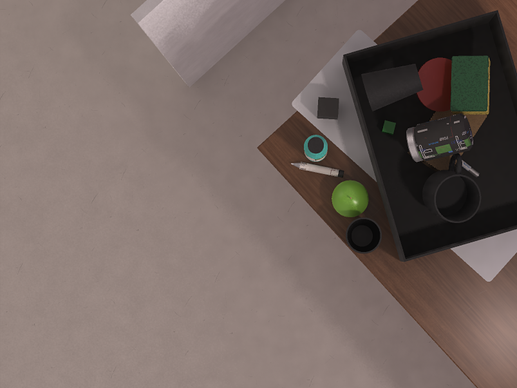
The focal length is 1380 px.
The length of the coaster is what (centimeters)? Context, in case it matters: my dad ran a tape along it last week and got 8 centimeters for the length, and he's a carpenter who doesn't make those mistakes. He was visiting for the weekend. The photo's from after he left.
8 centimeters
